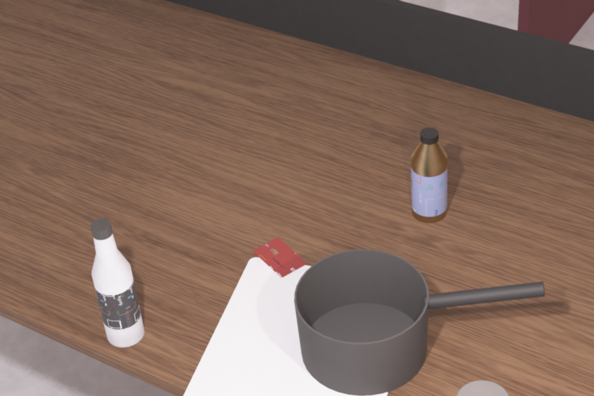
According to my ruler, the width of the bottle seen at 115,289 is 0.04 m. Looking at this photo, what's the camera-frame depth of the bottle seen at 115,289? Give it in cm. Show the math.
True size = 4.0 cm, as given
Edges: (95, 286), (133, 277)
Apparent size = √((133 - 95)² + (286 - 277)²) = 39 px
Focal length ≈ 1240 px
Distance = focal length · true size / apparent size = 1240 · 4.0 / 39 = 127.2 cm
